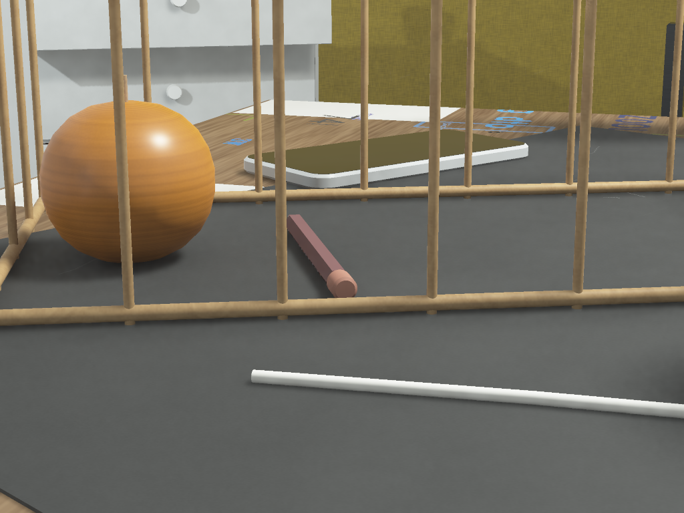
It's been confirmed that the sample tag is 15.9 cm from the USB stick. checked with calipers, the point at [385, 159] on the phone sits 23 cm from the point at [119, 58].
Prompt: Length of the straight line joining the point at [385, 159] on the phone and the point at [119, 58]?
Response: Straight line: 23 cm.

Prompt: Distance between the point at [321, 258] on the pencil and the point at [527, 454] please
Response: 13.4 cm

